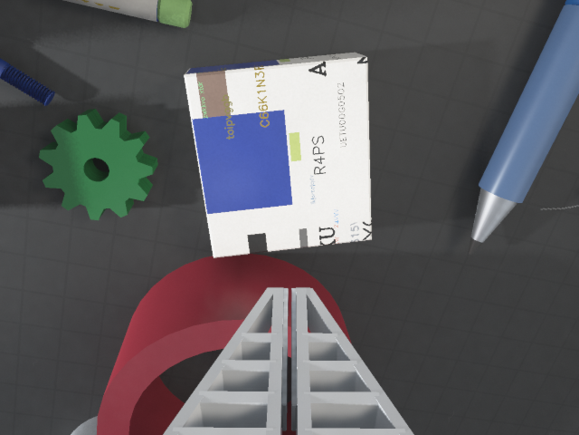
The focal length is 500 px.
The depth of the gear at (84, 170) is 17.5 centimetres.
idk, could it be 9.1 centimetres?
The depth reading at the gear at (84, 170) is 17.5 centimetres.
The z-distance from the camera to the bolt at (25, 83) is 16.6 centimetres.
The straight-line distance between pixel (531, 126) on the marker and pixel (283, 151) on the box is 9 centimetres.
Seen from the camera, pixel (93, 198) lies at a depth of 17.8 centimetres.
